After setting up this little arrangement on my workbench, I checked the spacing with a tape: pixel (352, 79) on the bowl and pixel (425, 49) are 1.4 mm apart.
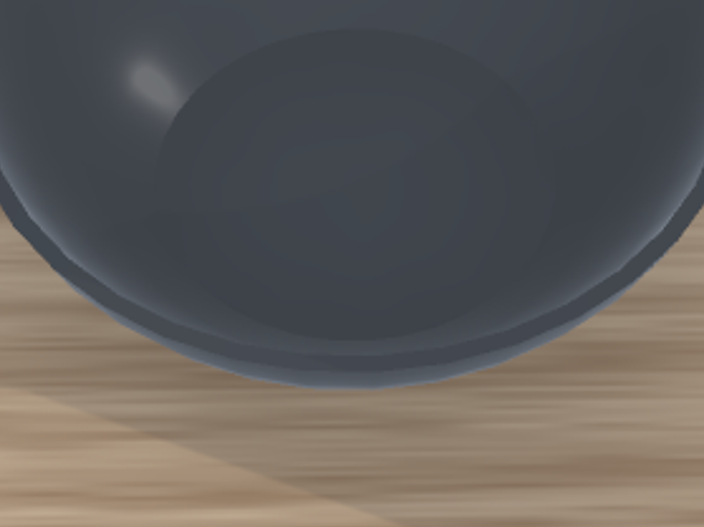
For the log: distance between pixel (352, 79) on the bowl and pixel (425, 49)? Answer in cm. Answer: It looks closer to 1.4 centimeters, so I'd double-check that 1.4 mm.
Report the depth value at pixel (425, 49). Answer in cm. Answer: 69.4 centimeters, roughly.
